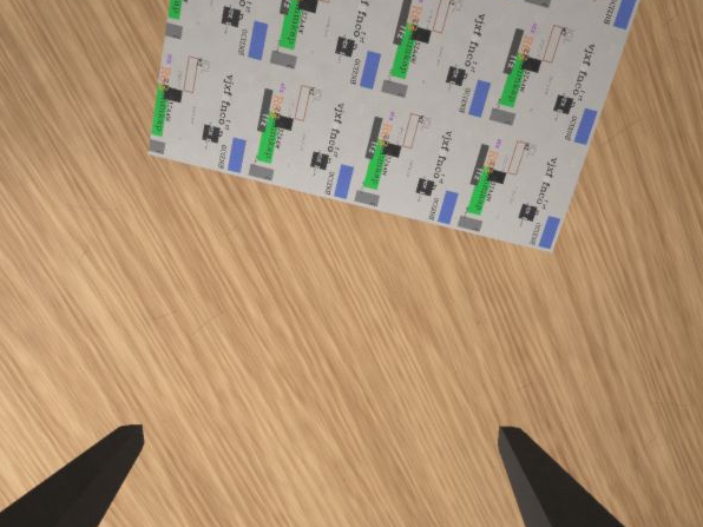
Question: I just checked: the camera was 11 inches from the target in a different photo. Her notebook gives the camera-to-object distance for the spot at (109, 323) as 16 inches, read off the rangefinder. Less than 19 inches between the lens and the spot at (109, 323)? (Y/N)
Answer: Y

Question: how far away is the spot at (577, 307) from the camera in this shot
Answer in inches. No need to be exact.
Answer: approx. 16 inches

